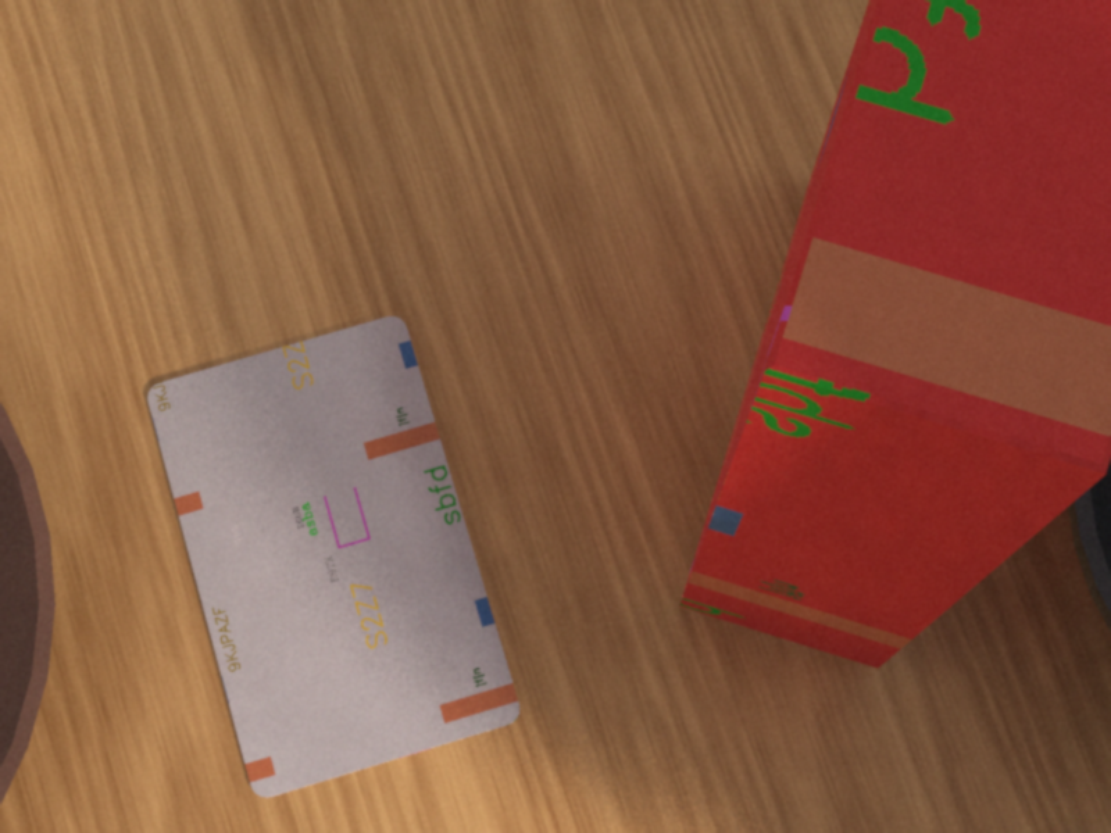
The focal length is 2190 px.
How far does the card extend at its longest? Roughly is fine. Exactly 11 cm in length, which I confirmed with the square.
11 cm.
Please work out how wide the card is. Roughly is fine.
7 cm.
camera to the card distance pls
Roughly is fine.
56 cm.
